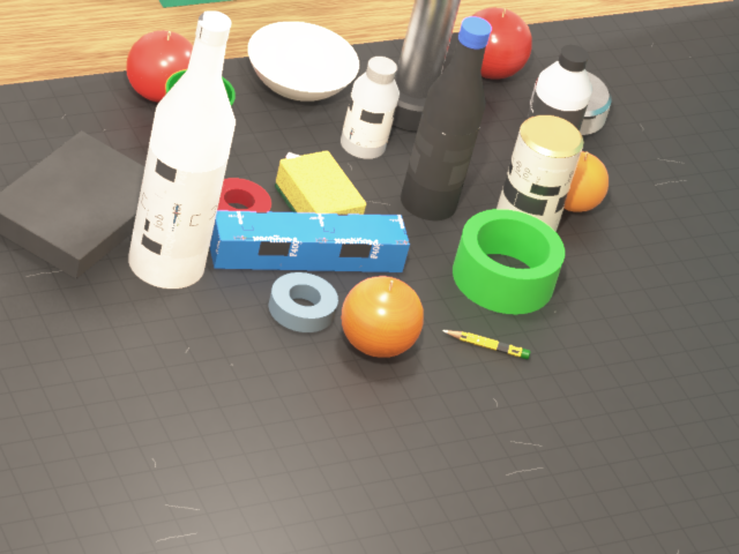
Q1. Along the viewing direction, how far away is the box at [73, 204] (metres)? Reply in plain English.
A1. The distance between the lens and the box at [73, 204] is 2.86 m.

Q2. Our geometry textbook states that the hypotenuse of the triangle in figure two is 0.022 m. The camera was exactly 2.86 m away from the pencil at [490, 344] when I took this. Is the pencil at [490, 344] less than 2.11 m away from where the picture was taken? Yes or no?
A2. no

